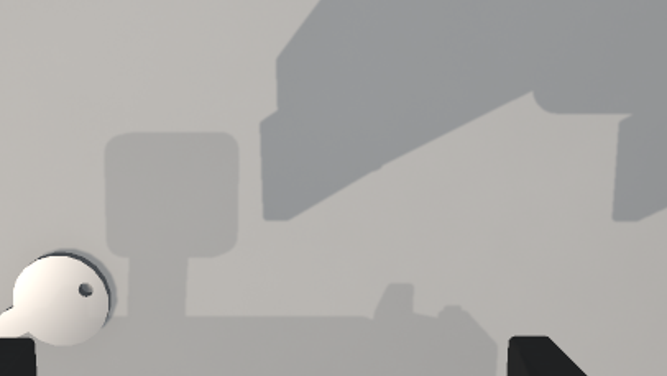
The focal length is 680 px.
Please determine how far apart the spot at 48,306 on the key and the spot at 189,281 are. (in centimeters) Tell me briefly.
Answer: ~3.9 centimeters
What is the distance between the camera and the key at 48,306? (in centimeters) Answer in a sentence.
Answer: I'd estimate 17.8 centimeters.
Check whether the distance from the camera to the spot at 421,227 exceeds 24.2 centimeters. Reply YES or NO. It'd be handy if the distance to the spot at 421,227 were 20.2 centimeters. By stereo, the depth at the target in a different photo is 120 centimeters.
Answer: NO
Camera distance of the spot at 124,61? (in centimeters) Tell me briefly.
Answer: Close to 16.8 centimeters.
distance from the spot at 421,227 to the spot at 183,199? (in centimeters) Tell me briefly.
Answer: About 6.4 centimeters, straight-line.
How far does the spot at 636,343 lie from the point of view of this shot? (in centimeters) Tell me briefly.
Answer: About 19.8 centimeters from the camera.
